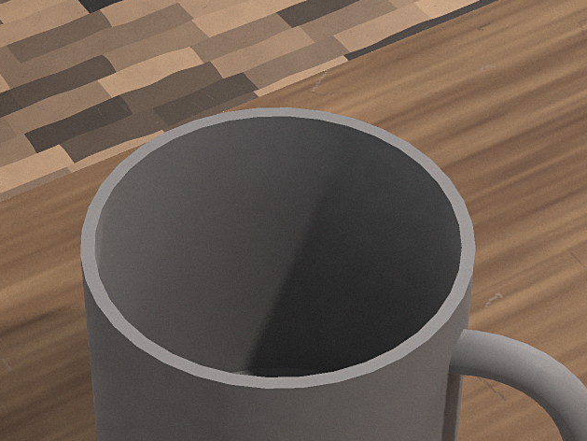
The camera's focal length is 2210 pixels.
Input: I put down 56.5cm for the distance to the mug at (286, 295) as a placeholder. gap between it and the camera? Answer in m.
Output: around 0.549 m
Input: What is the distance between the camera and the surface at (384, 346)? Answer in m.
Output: around 0.547 m
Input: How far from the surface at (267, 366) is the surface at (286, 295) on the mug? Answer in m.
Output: around 0.027 m
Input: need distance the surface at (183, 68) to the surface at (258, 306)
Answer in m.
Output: around 1.324 m
